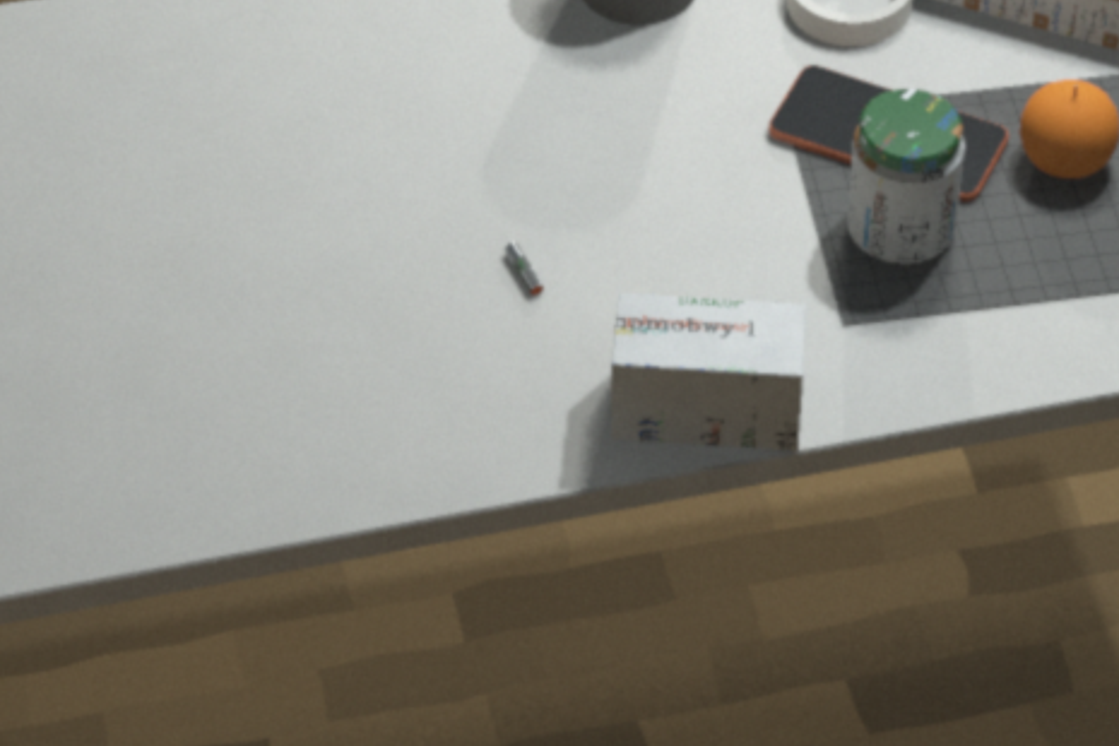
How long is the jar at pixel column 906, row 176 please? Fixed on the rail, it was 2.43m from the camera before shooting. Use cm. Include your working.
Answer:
Distance from the camera = 243.0 cm (your figure)
Opposite edges: (900, 262), (913, 89)
Apparent size = √((913 - 900)² + (262 - 89)²) = 173 px
Focal length ≈ 3580 px
True size = distance from the camera × apparent size / focal length = 243.0 × 173 / 3580 = 11.7 cm
